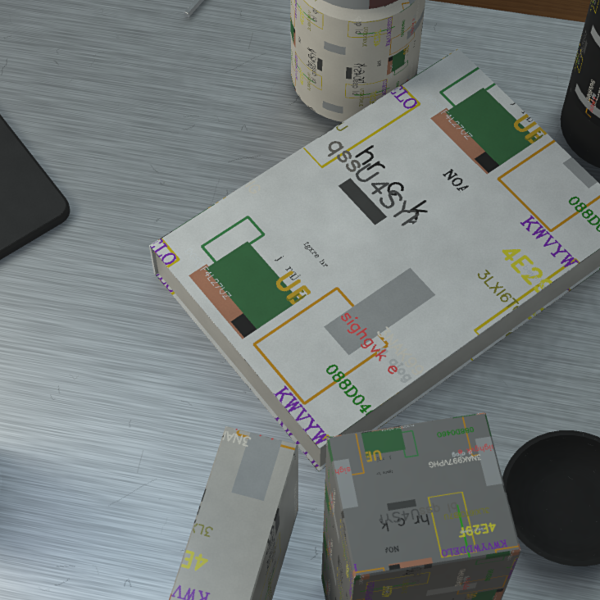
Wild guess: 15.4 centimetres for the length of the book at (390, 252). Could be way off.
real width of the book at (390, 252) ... 17.1 centimetres.
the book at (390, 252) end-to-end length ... 24.8 centimetres.
